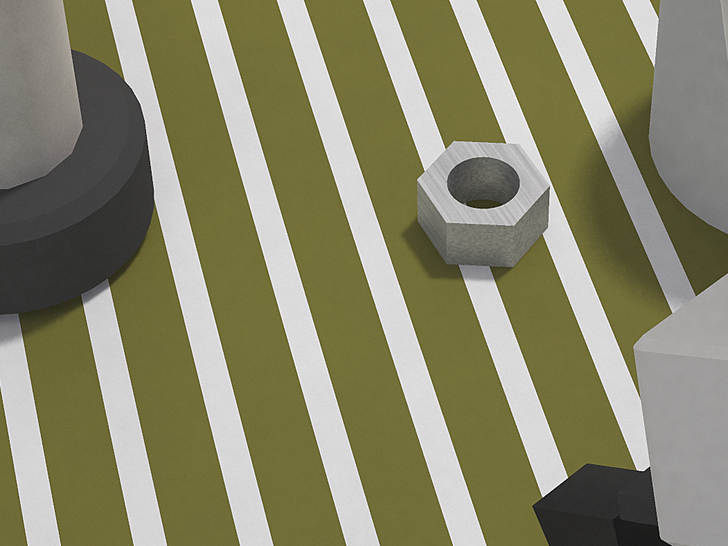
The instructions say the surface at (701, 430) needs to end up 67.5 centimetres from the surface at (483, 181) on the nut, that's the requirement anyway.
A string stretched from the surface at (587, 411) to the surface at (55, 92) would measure 16.4 centimetres.
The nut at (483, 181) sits 67.1 centimetres from the camera.
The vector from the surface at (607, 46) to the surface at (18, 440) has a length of 22.2 centimetres.
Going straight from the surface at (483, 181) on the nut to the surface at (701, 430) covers 29.7 centimetres.
